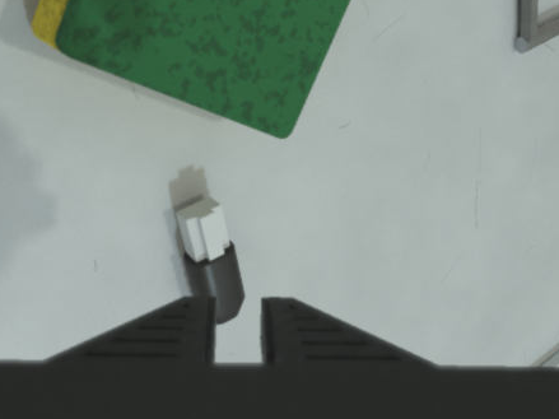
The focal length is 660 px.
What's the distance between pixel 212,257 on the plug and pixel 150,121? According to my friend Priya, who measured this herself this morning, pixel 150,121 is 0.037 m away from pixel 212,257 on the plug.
0.037 m.
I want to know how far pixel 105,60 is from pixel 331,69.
0.074 m.
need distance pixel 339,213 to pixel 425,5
0.063 m.
